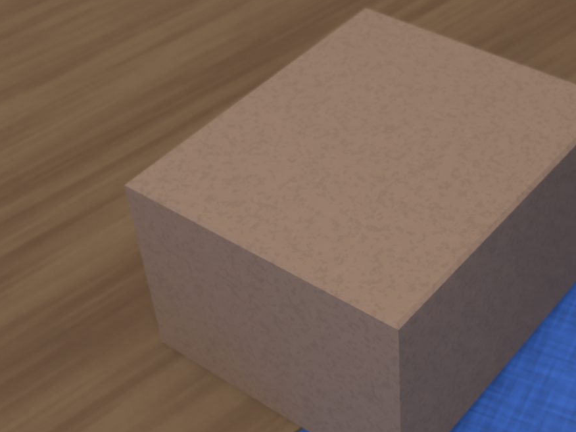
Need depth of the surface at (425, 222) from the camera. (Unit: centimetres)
20.1 centimeters
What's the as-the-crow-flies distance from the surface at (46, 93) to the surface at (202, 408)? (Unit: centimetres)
13.3 centimeters
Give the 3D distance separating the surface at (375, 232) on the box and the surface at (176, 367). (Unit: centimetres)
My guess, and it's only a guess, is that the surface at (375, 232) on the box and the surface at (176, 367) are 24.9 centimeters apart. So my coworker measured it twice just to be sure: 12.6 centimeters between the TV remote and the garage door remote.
6.7 centimeters
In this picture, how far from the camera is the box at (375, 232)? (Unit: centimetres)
20 centimeters
